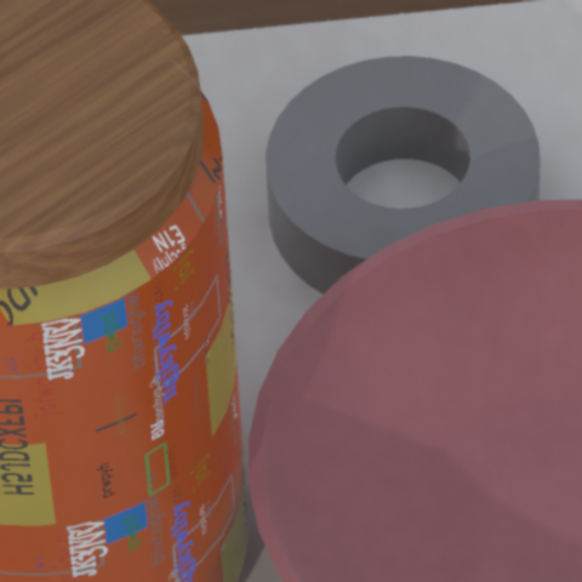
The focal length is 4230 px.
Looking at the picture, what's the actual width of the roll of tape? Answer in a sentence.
Measured across, the roll of tape comes to 0.066 meters.

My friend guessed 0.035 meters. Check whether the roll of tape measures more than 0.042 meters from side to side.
yep

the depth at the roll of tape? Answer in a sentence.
The roll of tape has a depth from the camera of 1.016 meters.

